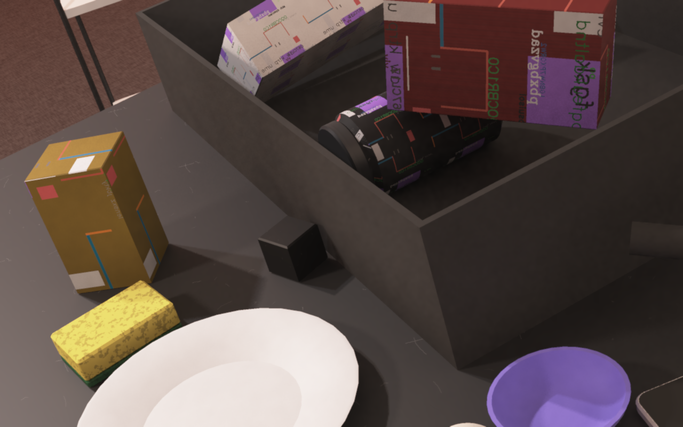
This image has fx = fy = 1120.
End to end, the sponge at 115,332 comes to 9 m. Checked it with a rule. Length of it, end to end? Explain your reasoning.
9 m can't be right, so I'll go by the picture.
Depth ≈ 87.8 cm
Opposite edges: (66, 364), (167, 299)
Size in the image = √((167 - 66)² + (364 - 299)²) = 120 px
Real size = depth × size in the image / focal length = 87.8 × 120 / 1120 = 9.4 cm
